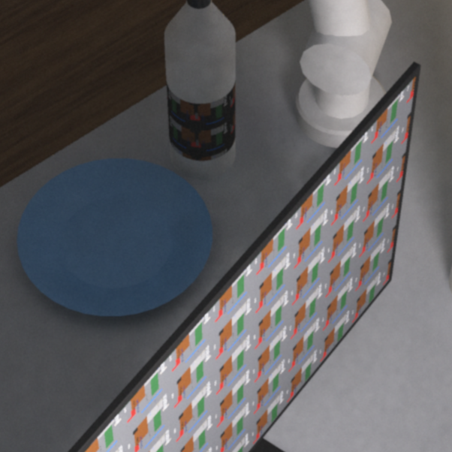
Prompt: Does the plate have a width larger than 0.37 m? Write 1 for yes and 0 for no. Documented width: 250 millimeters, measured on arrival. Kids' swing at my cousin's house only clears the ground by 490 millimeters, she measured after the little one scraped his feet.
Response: 0

